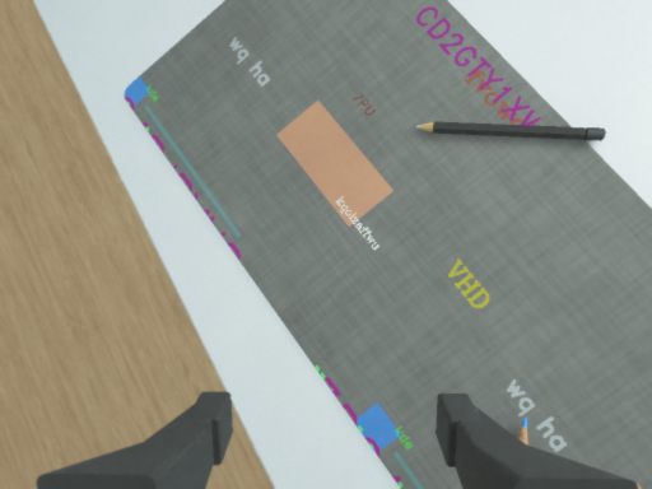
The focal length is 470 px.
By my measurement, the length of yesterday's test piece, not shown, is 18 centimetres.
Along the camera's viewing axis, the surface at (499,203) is 27.7 centimetres out.
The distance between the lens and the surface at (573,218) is 26.8 centimetres.
